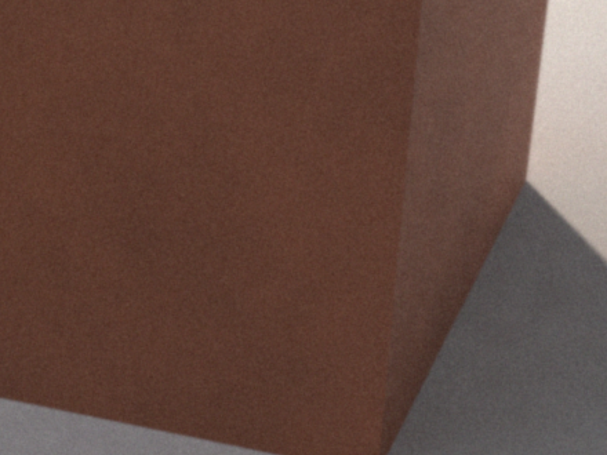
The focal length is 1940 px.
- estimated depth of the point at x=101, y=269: 593 mm.
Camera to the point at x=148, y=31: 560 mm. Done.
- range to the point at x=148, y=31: 560 mm.
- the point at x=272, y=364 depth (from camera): 590 mm.
